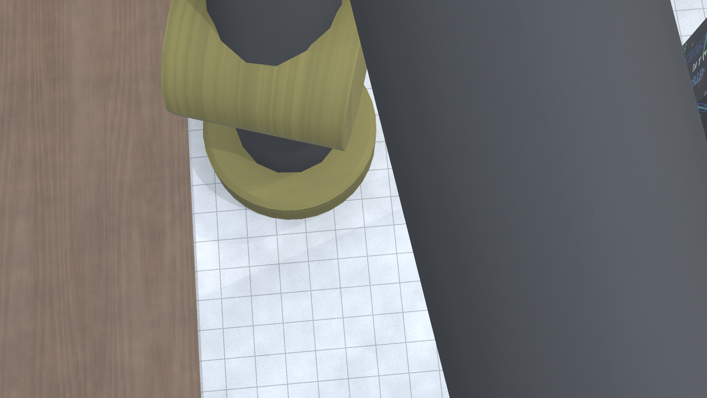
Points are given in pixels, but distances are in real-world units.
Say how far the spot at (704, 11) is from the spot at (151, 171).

1.08 meters

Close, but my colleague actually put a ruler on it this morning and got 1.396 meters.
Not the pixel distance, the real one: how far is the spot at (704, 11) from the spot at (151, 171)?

1.396 meters

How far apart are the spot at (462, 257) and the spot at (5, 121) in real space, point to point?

1.983 meters

